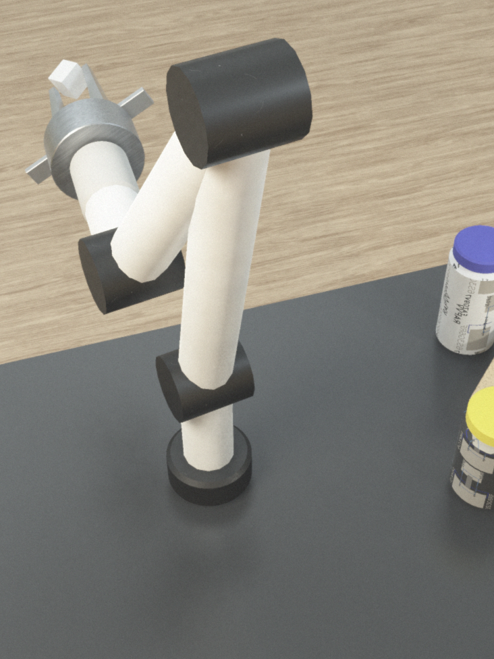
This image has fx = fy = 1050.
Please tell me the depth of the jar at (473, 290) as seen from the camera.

989 millimetres.

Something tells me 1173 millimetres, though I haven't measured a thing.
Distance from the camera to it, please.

989 millimetres.

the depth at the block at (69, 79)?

953 millimetres.

